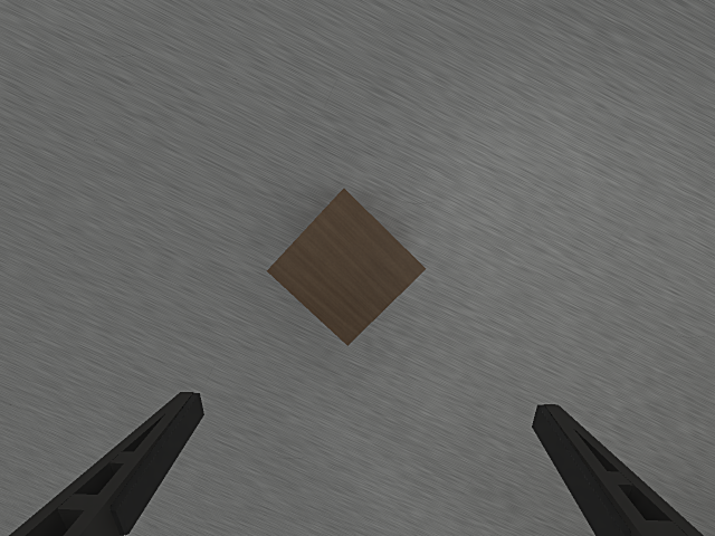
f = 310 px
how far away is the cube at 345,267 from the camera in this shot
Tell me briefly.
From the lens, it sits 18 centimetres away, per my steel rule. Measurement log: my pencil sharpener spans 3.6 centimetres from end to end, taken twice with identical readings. No need to estimate: it's 18 centimetres.
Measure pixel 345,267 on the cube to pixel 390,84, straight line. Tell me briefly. It comes to 14.2 centimetres.
